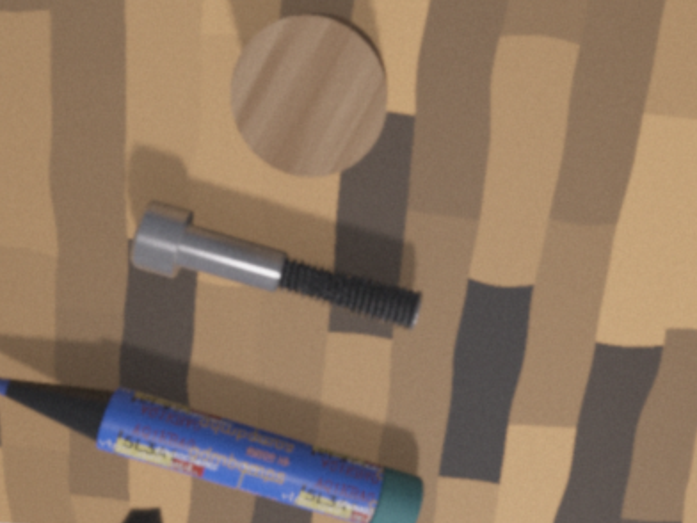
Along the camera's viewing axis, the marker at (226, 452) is 22.8 cm out.
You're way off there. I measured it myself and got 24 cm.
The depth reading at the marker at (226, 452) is 24 cm.
